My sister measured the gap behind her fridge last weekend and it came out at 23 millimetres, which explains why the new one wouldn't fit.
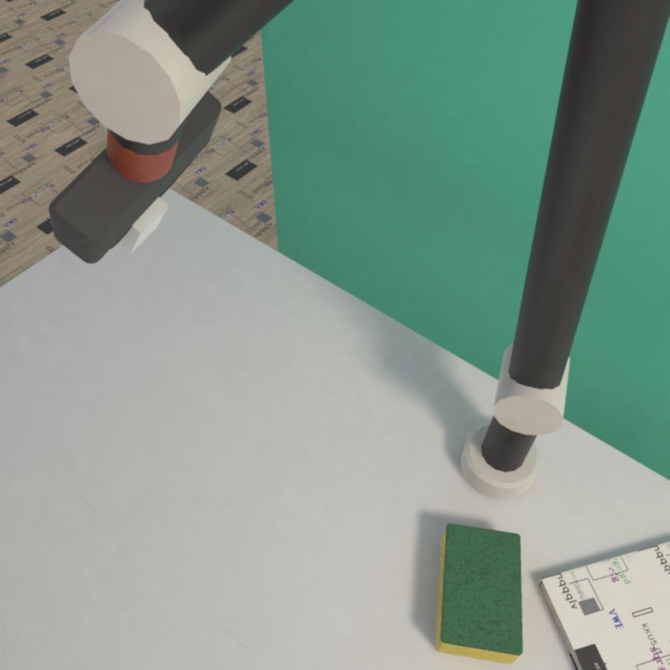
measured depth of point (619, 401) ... 1032 millimetres
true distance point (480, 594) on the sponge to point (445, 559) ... 41 millimetres
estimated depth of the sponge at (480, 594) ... 576 millimetres
